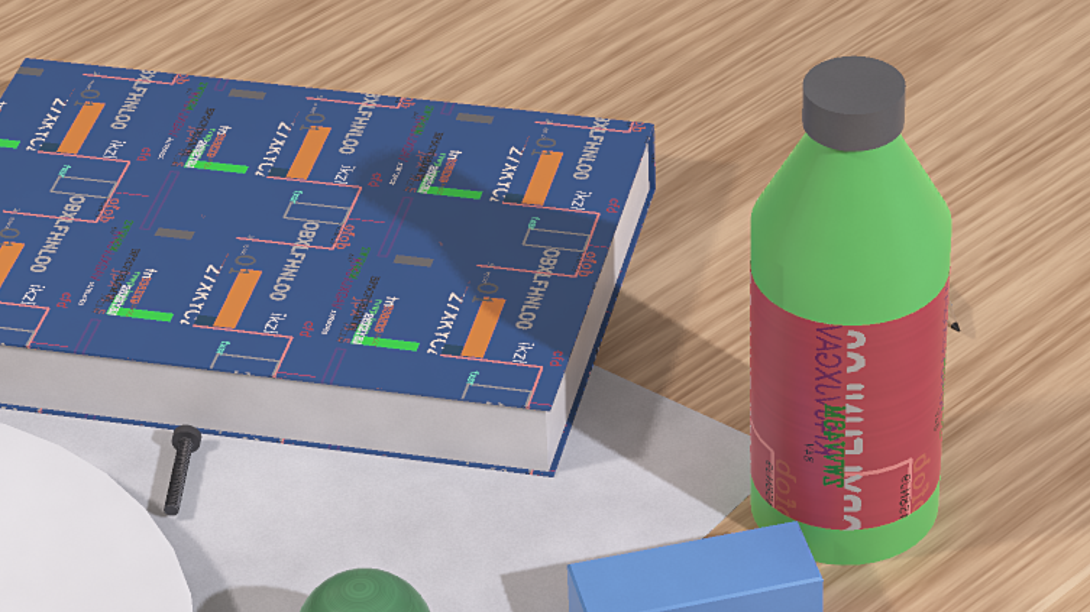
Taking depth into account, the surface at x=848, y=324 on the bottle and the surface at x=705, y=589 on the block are 93 millimeters apart.
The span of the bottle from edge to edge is 59 millimeters.
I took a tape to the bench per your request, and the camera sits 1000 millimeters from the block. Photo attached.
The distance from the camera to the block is 1000 millimeters.
